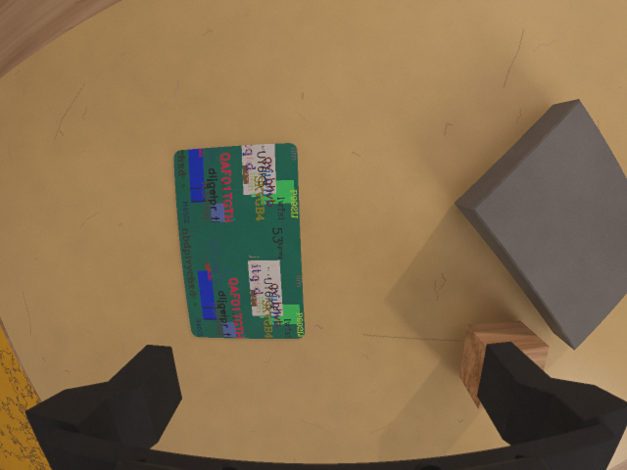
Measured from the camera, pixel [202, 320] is 0.168 m away.
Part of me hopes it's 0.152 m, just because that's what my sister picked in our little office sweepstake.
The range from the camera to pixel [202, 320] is 0.168 m.
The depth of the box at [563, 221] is 0.131 m.
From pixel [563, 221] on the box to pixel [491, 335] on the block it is 0.059 m.
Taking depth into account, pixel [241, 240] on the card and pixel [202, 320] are 0.044 m apart.
